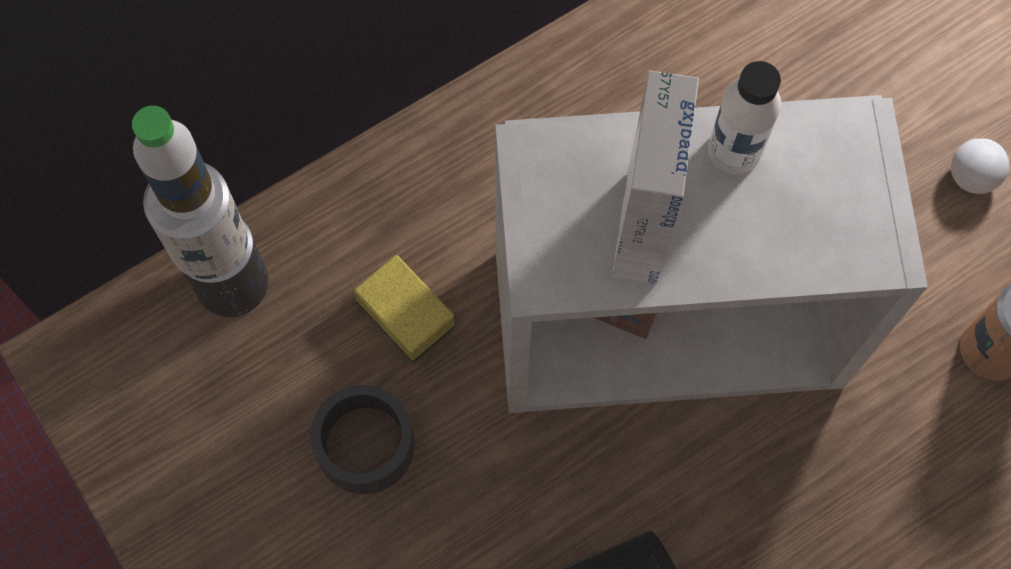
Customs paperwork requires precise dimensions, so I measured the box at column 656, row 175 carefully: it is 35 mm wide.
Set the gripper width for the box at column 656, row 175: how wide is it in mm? 35 mm
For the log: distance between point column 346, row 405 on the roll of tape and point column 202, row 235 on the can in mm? about 214 mm
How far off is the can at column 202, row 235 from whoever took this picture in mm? about 1102 mm
